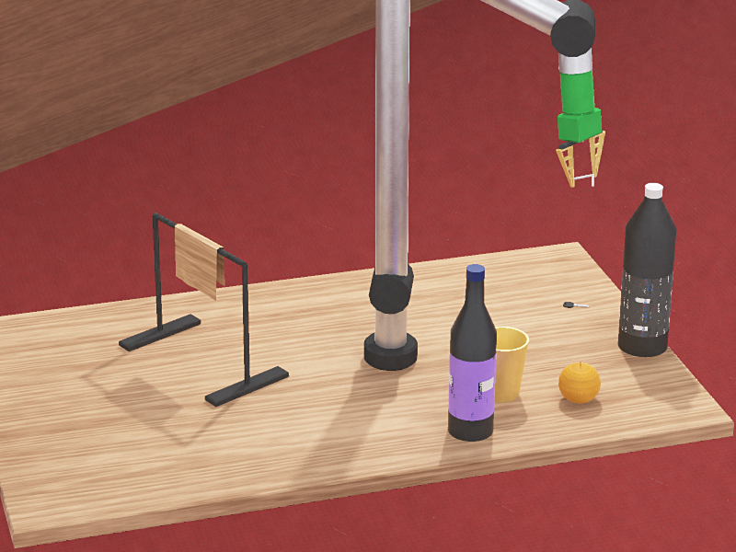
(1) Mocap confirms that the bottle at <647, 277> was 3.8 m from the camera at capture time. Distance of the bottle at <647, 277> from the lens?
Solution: You said it's 3.8 m.
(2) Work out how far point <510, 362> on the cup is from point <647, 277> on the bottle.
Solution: Straight line: 0.31 m.
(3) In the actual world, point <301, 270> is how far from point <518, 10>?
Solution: 2.33 m
